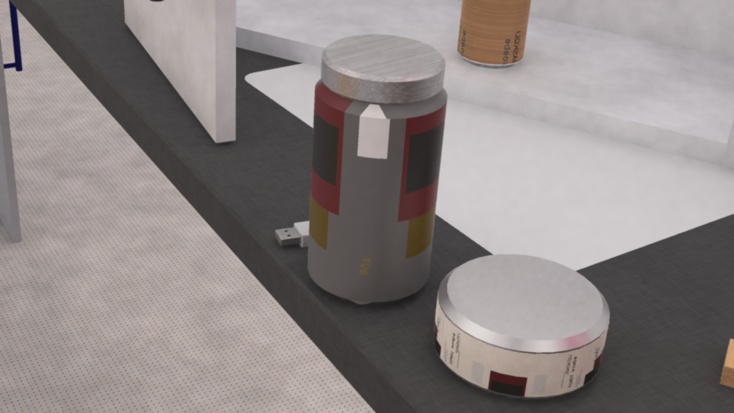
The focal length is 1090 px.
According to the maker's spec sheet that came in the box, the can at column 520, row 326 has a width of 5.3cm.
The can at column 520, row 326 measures 5.3cm across.
